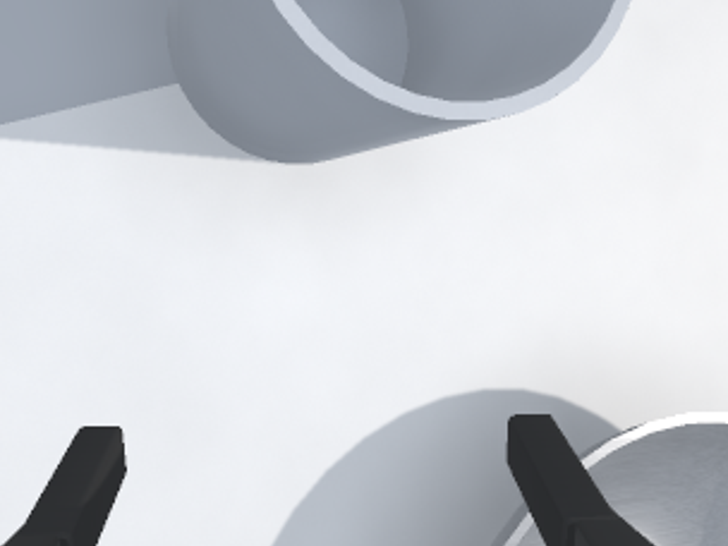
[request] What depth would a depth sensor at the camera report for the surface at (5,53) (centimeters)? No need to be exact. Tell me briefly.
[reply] The surface at (5,53) is at a depth of 16 centimeters.
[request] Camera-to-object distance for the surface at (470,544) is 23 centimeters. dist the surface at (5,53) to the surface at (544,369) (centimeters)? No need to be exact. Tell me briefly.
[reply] Measured in 3D, the distance from the surface at (5,53) to the surface at (544,369) is 19 centimeters.
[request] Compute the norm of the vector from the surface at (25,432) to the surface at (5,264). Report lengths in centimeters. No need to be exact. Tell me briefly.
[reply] Between the surface at (25,432) and the surface at (5,264), the distance is 4 centimeters.
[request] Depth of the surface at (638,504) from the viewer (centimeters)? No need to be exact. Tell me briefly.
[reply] Seen from the camera, the surface at (638,504) lies at a depth of 25 centimeters.
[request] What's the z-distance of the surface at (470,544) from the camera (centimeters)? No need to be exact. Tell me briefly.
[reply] The range from the camera to the surface at (470,544) is 23 centimeters.
